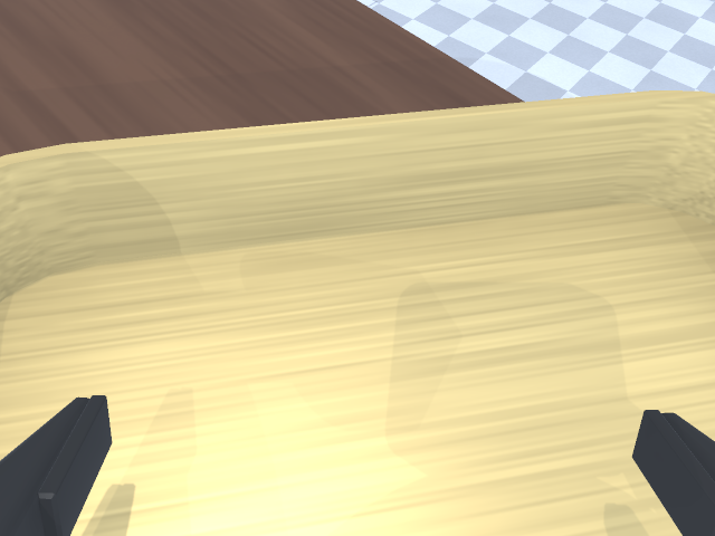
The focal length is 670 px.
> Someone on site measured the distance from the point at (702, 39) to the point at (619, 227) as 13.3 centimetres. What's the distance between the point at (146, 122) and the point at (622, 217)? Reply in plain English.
It comes to 15.8 centimetres.
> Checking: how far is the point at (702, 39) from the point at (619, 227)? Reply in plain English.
The stated value is 13.3 centimetres.
